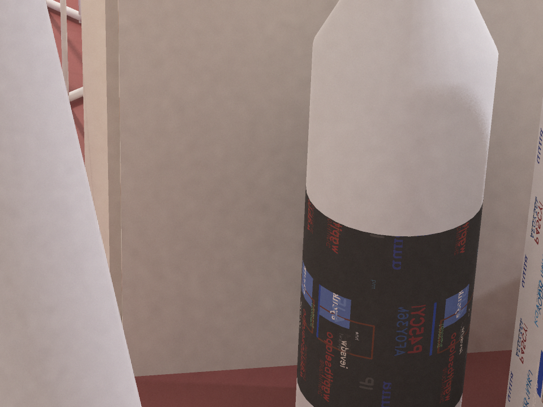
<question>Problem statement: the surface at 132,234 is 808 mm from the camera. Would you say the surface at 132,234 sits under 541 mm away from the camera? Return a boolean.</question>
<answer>false</answer>
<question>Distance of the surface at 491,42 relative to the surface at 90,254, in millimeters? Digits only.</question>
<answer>270</answer>
